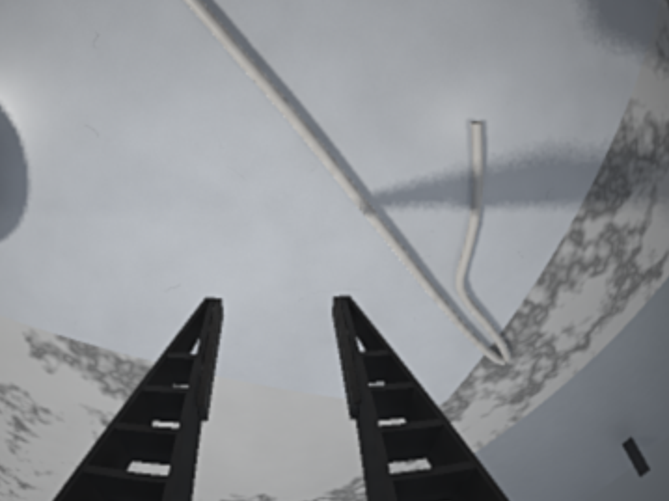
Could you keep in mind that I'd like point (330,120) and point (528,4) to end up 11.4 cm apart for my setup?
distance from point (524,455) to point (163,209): 245.7 cm
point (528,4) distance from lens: 13.1 cm
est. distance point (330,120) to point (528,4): 10 cm
